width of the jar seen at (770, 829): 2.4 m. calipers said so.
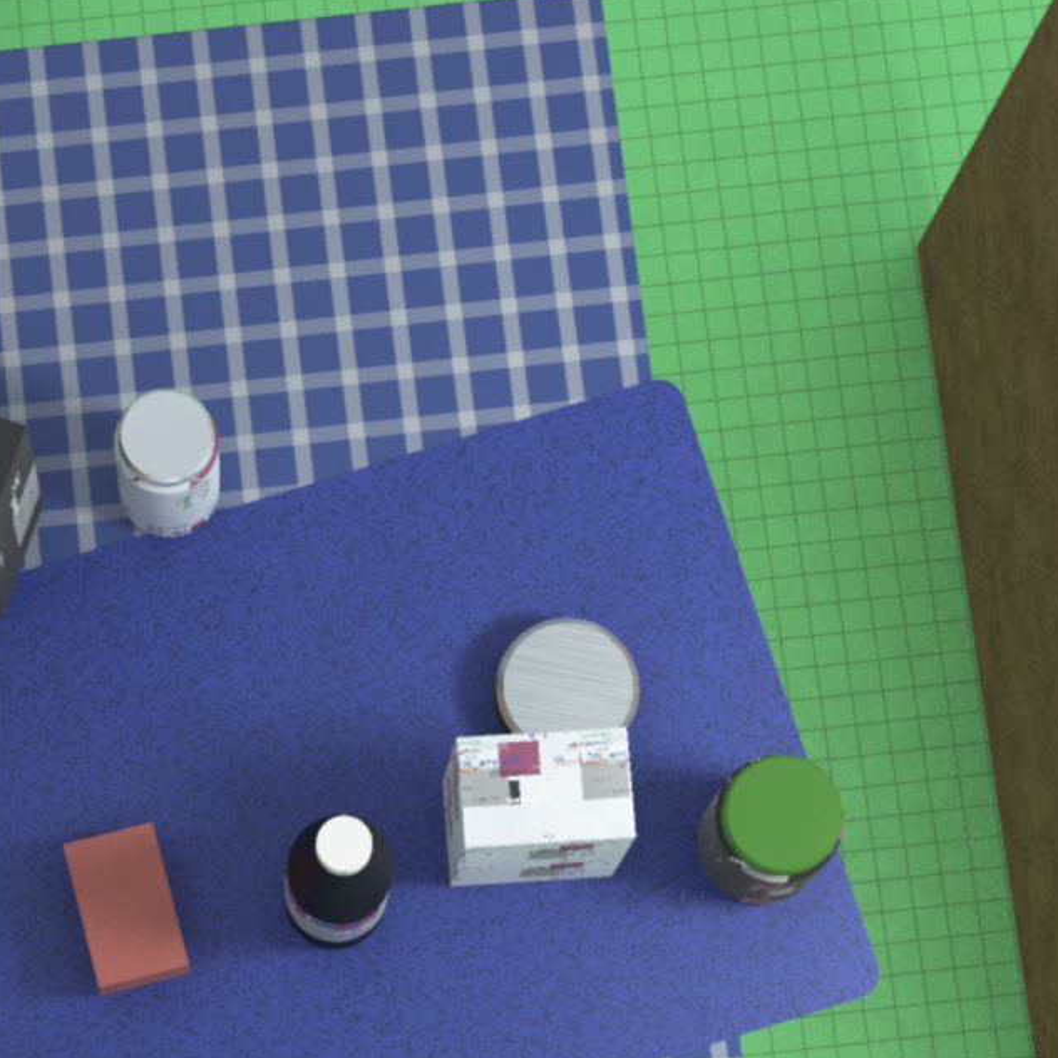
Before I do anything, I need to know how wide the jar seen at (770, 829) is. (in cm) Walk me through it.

2.4 m can't be right, so I'll go by the picture.
Distance from the camera ≈ 252.1 cm
Endpoints: (718, 792), (822, 865)
Apparent span = √((822 - 718)² + (865 - 792)²) = 127 px
Focal length ≈ 4430 px
Physical span = distance from the camera × apparent span / focal length = 252.1 × 127 / 4430 = 7.2 cm
